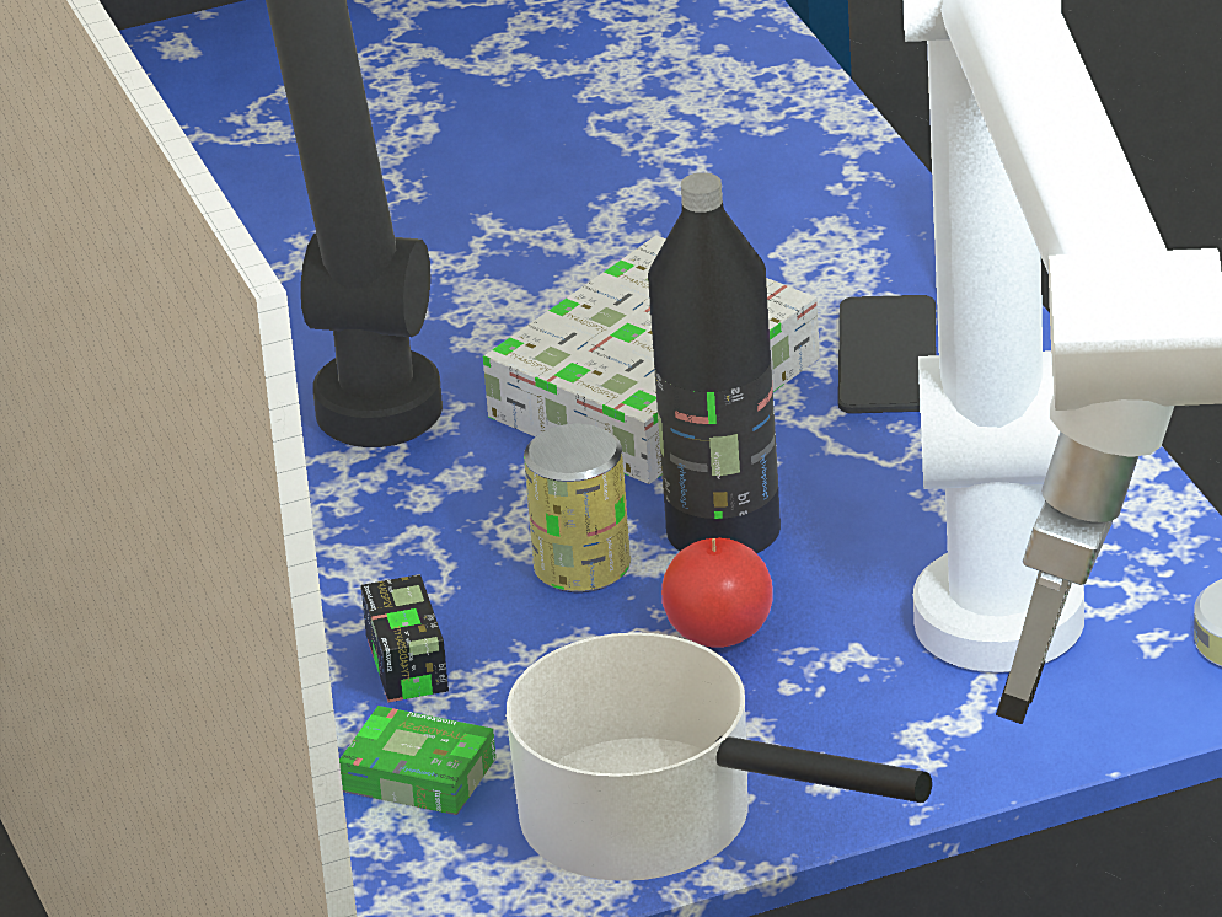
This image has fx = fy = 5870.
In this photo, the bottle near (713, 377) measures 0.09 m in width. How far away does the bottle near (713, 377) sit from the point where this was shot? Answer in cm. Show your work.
Physical size ≈ 9.0 cm (from the question)
Opposite edges: (654, 367), (770, 360)
Size in the image = √((770 − 654)² + (367 − 360)²) = 116 px
Depth = focal length × physical size ÷ size in the image = 5870 × 9.0 ÷ 116 = 455.4 cm
